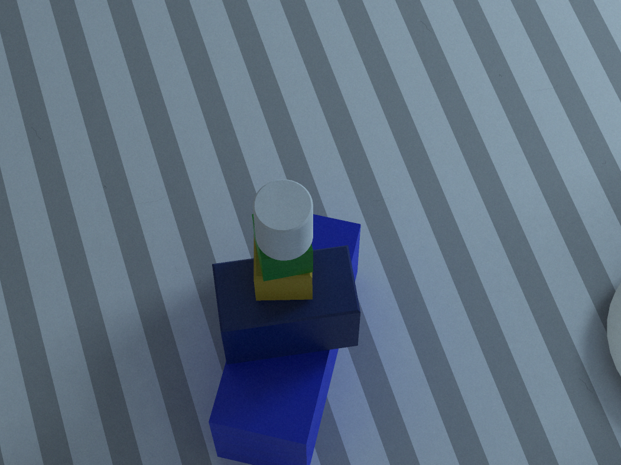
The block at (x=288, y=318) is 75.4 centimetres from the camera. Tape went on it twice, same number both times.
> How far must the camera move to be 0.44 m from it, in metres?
0.314 m
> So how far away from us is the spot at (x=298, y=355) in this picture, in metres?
0.806 m
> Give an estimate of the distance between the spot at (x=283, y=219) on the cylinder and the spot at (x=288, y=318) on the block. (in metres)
0.103 m
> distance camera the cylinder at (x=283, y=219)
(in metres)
0.67 m
